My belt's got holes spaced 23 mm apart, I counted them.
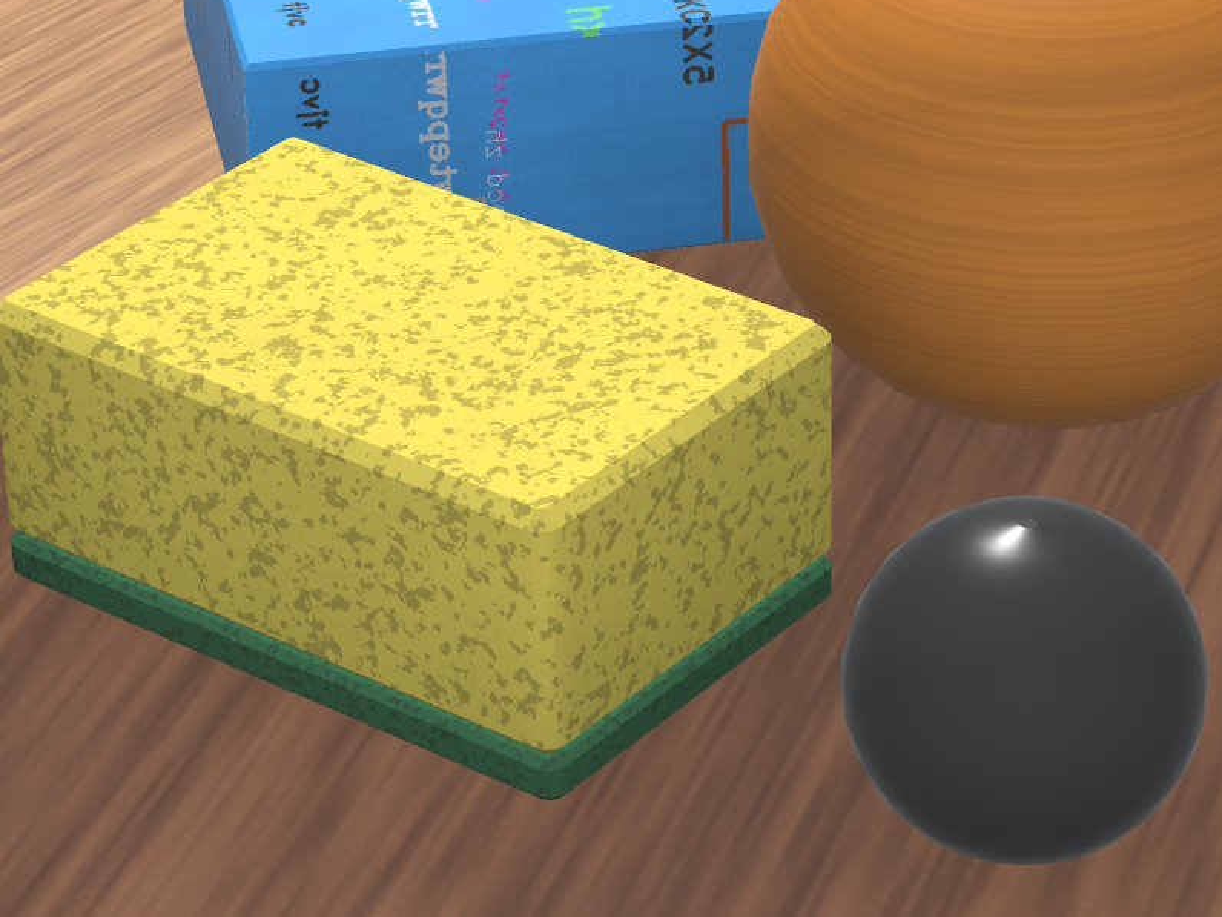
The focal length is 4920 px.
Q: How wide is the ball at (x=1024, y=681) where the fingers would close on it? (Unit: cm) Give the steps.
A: Distance ≈ 56.6 cm
Edges: (842, 680), (1207, 680)
Apparent size = 1207 - 842 = 365 px
True size = distance * apparent size / focal length = 56.6 * 365 / 4920 = 4.2 cm
